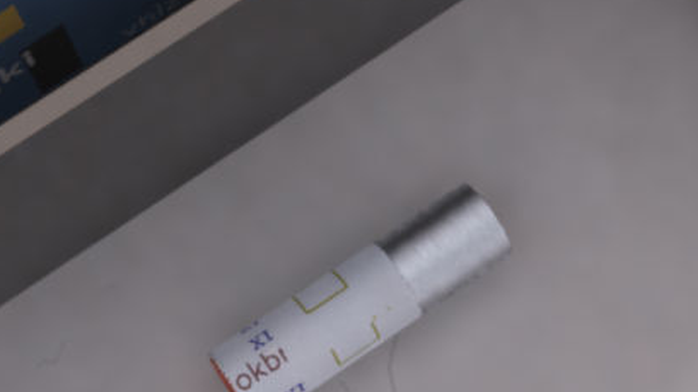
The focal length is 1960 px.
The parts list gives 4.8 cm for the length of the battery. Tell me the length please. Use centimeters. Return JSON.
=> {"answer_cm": 4.8}
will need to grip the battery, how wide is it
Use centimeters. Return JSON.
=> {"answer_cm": 1.3}
